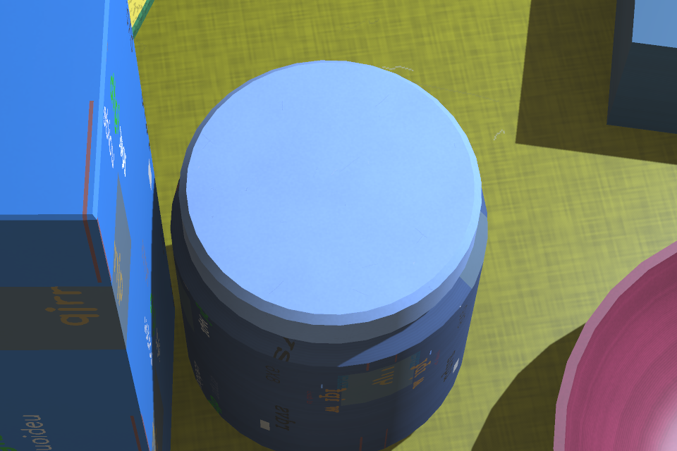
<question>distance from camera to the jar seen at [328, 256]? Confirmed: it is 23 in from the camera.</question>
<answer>23 in.</answer>
